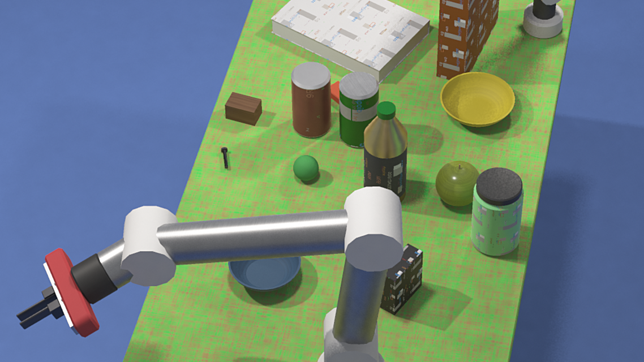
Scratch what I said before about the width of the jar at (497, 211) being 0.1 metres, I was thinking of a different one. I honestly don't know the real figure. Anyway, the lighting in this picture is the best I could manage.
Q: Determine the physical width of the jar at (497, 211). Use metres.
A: 0.08 m
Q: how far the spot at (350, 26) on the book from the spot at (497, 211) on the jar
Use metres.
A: 0.57 m
